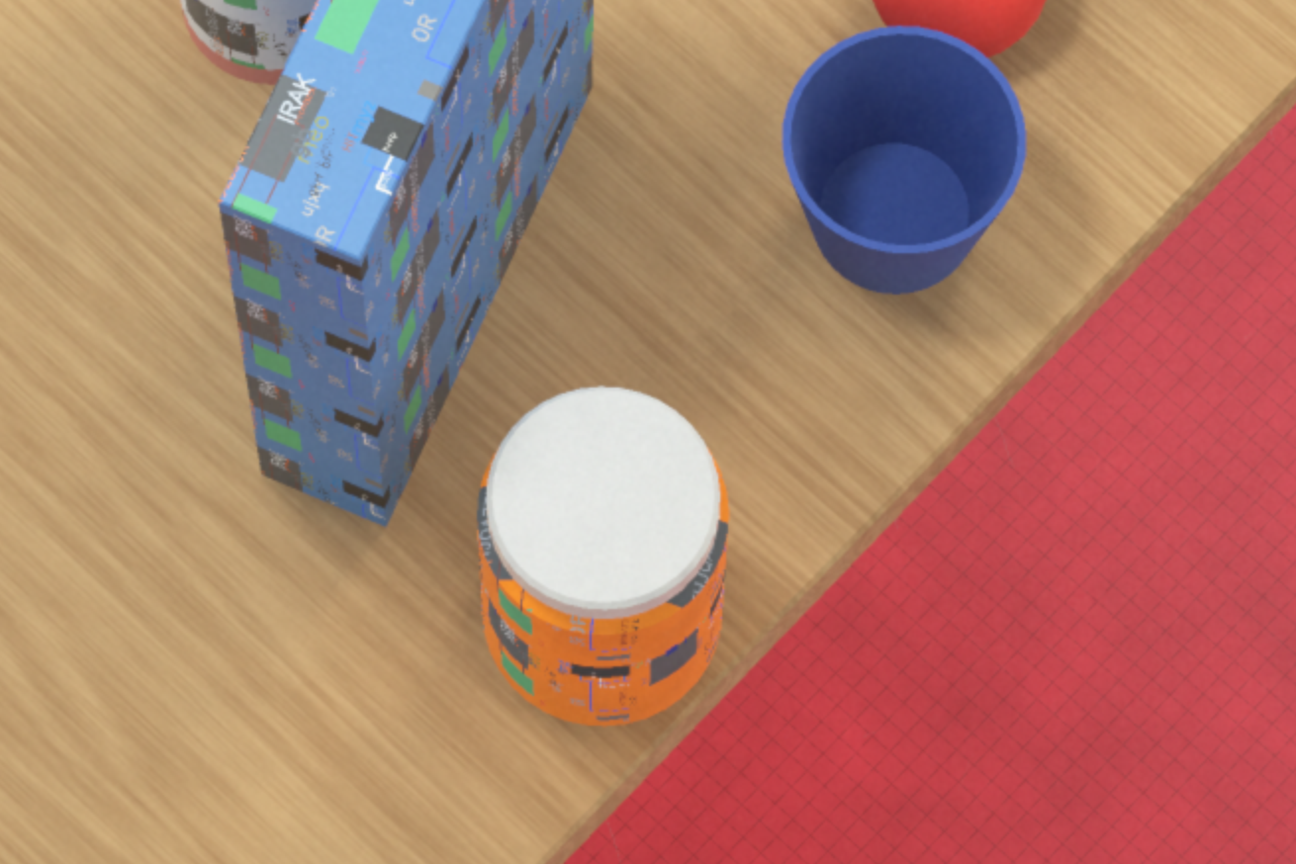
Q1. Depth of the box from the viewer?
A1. 1.97 meters.

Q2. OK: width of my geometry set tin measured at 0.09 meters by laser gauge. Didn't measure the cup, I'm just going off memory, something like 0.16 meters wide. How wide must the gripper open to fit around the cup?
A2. 0.09 meters.

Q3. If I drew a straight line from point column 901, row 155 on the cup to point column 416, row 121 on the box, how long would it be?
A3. 0.34 meters.

